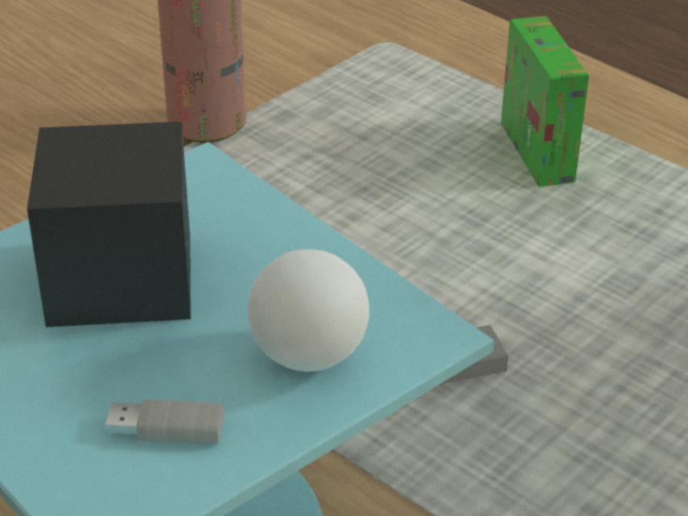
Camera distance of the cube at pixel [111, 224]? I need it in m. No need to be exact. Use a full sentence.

The scene depth at the cube at pixel [111, 224] is 0.53 m.

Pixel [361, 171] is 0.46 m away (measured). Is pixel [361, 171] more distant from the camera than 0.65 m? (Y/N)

N.

